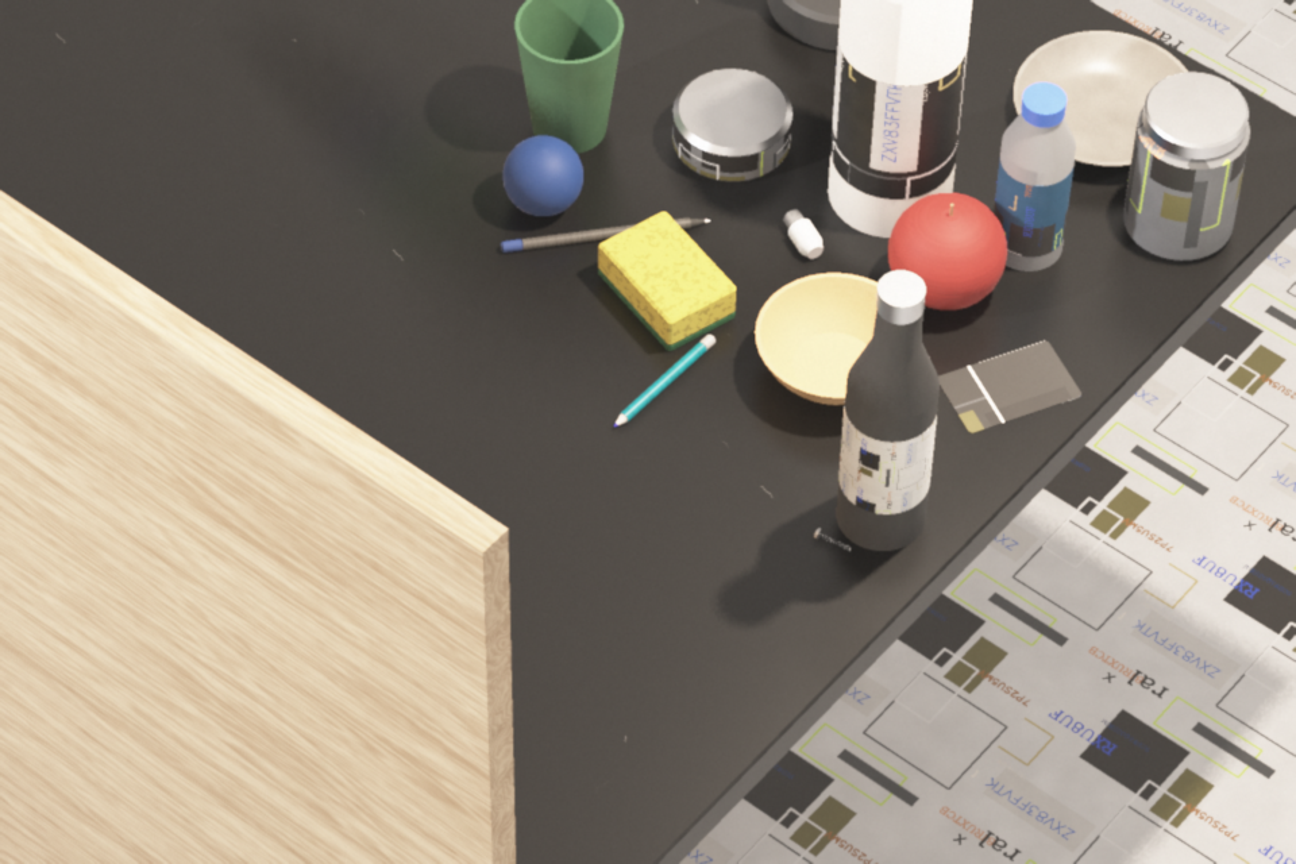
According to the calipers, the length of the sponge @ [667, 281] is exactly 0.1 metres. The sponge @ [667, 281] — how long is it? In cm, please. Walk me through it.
Actual size = 10.0 cm, as given
So the length is 10.0 cm.
